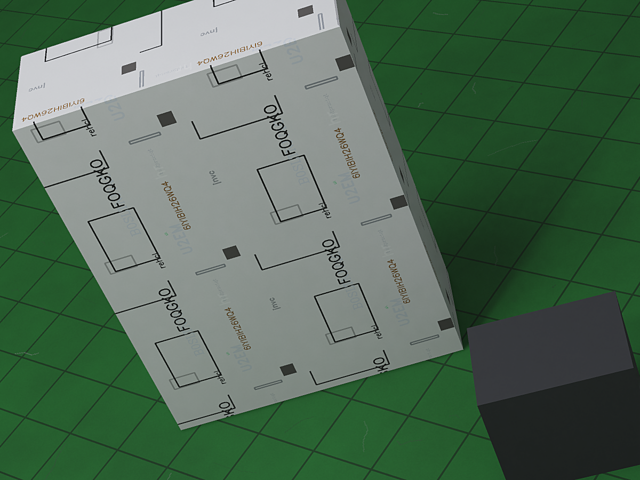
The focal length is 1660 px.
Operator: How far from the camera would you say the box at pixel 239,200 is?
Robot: The camera sees the box at pixel 239,200 at a depth of 77.9 cm.
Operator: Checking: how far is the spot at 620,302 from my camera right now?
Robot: The distance from the camera to the spot at 620,302 is 84.1 cm.
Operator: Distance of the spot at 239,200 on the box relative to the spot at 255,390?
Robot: From the spot at 239,200 on the box to the spot at 255,390 it is 12.5 cm.
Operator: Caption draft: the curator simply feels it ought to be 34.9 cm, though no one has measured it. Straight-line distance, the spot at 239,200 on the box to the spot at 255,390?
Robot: A straight line from the spot at 239,200 on the box to the spot at 255,390 would be 12.5 cm long.
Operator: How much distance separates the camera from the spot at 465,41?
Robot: The depth of the spot at 465,41 is 105.1 cm.
